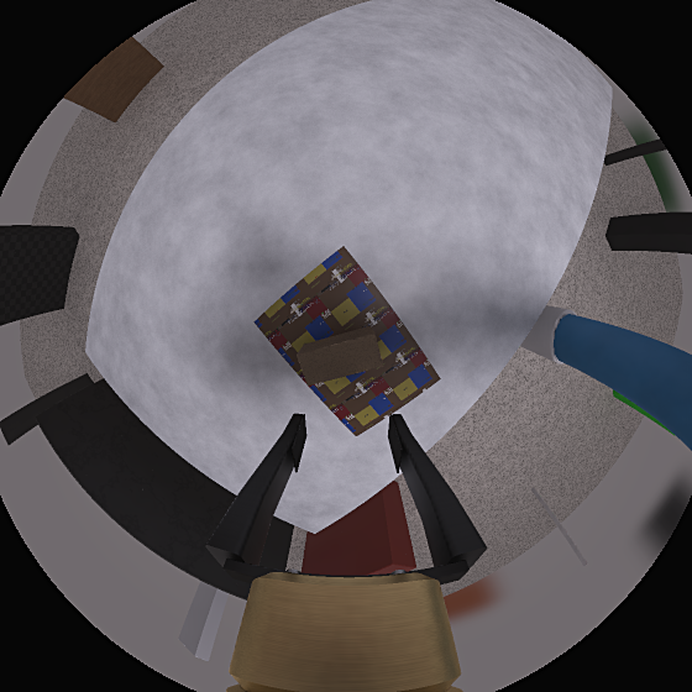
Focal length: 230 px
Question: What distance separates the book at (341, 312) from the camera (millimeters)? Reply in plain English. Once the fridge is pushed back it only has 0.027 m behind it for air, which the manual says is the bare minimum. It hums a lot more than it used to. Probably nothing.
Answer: The book at (341, 312) sits about 256 mm away.

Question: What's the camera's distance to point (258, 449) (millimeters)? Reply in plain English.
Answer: I'd say 325 mm.

